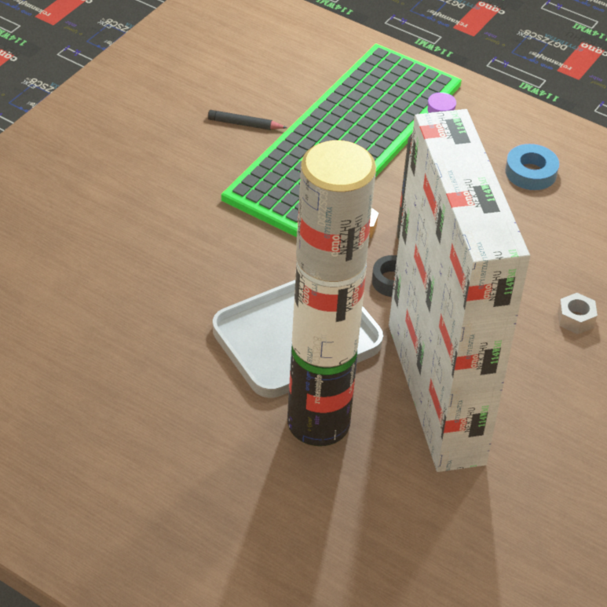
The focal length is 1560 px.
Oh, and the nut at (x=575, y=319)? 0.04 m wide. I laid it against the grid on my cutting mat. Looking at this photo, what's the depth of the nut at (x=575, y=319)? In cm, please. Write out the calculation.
Real size ≈ 4.0 cm (given)
Opposite edges: (559, 305), (595, 321)
Size in the image = sqrt((595 - 559)^2 + (321 - 305)^2) = 39 px
Distance = focal length * real size / size in the image = 1560 * 4.0 / 39 = 160.0 cm
